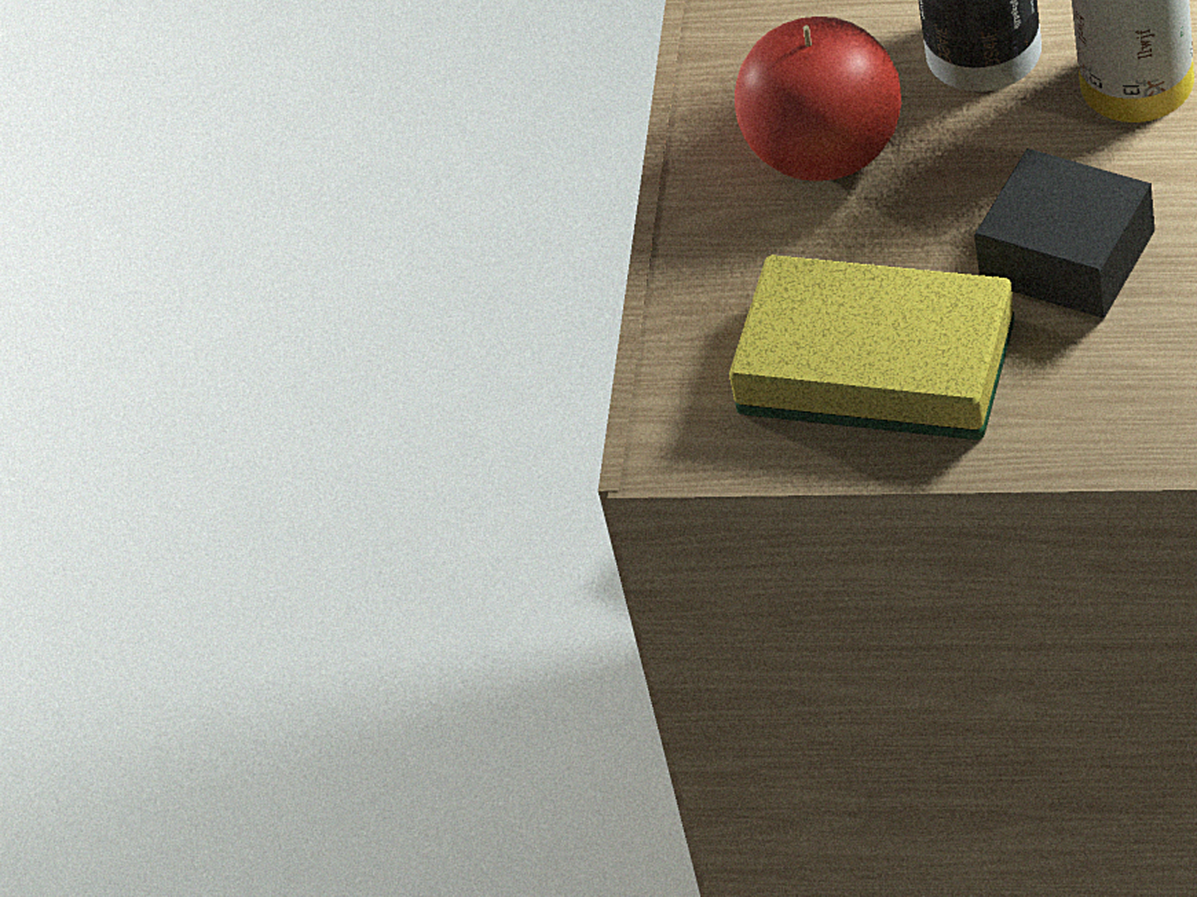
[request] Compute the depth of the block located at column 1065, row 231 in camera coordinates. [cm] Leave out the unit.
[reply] 169
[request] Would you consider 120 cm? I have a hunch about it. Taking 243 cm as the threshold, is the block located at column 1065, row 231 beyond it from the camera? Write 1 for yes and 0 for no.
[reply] 0
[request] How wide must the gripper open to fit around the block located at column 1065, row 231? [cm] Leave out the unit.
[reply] 7
